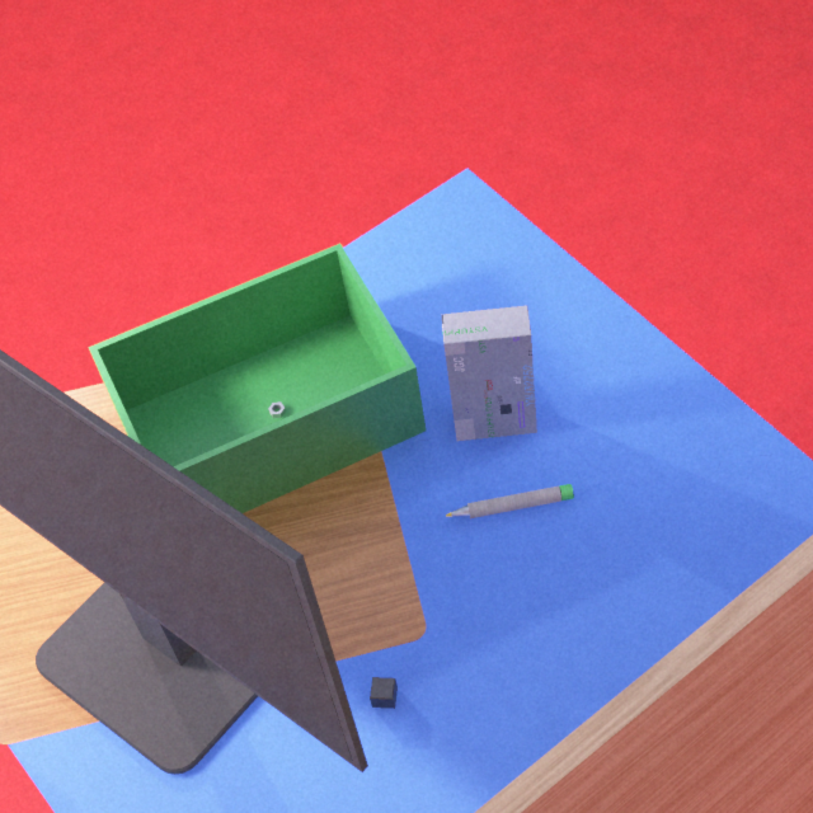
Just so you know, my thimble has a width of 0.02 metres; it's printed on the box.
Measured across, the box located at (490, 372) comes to 0.09 metres.
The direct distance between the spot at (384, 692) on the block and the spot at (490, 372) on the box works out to 0.35 metres.
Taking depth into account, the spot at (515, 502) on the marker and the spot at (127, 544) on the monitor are 0.48 metres apart.
